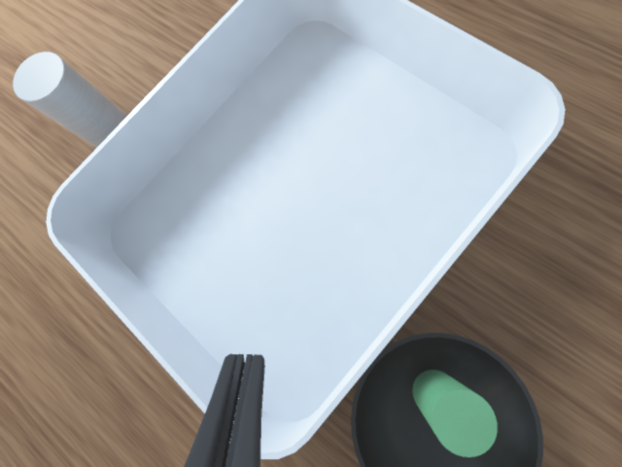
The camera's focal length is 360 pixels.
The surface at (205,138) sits 34 cm from the camera.
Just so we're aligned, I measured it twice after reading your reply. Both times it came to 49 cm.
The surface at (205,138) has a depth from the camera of 49 cm.
